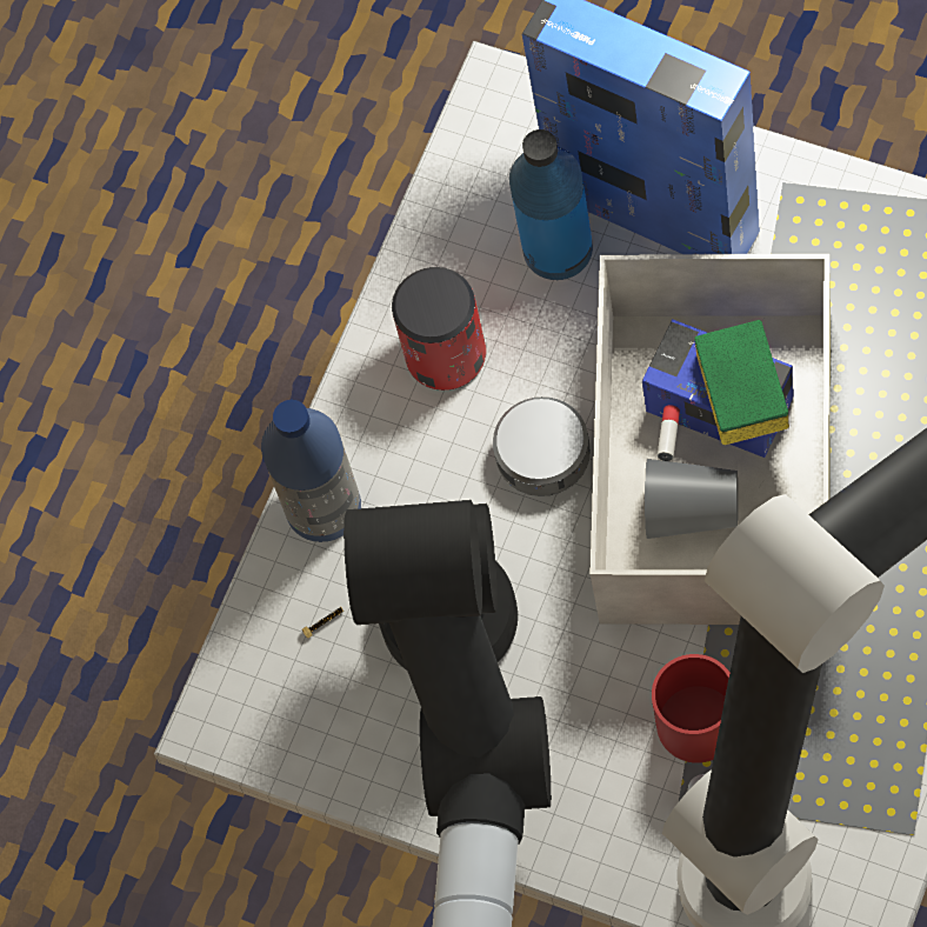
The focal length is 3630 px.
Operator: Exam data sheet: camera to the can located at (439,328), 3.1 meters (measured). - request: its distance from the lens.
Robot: 3.1 meters
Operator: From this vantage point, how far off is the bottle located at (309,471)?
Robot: 3.02 meters
